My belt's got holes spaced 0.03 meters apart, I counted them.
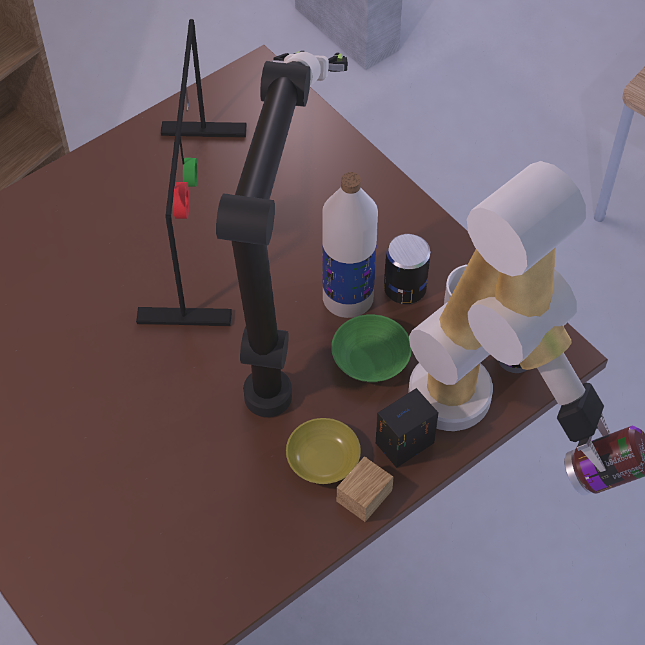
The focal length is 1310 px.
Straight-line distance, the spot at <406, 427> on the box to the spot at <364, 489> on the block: 0.11 meters.
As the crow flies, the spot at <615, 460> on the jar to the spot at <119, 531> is 0.76 meters.
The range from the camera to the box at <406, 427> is 2 meters.
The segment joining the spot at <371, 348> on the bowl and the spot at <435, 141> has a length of 1.52 meters.
